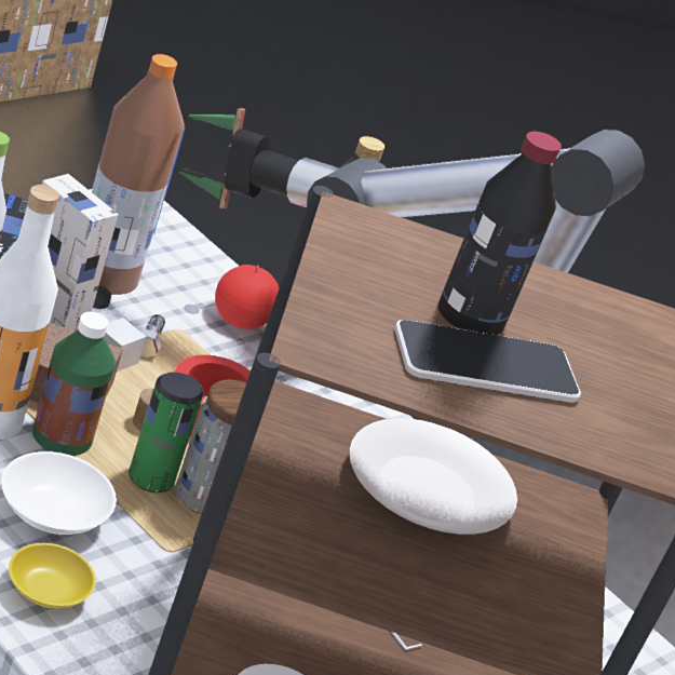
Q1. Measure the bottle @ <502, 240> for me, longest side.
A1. Roughly 0.18 m.

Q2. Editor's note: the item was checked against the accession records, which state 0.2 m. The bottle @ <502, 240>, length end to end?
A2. No need to estimate: it's 0.2 m.

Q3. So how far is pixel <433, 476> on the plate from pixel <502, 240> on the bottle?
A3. Straight line: 0.35 m.

